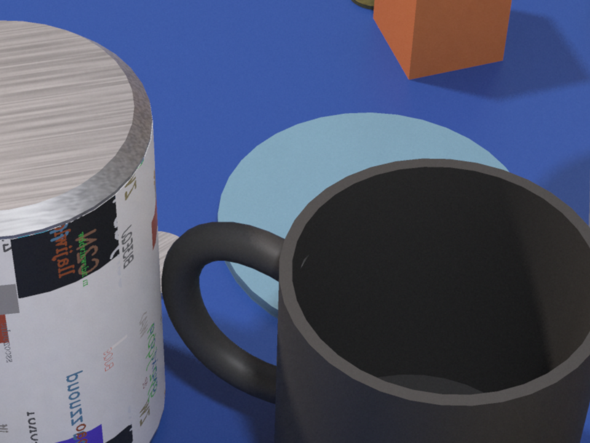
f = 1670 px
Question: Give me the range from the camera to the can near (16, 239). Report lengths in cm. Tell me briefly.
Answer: Estimated at 36.4 cm.

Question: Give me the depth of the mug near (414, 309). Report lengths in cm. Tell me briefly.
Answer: Roughly 45 cm from the viewpoint.

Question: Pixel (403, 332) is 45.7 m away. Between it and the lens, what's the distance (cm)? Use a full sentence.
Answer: Roughly 45.7 cm. The 45.7 m figure must have the wrong number or unit.

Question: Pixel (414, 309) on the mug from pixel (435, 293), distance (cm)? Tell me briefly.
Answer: Approximately 0.8 cm.

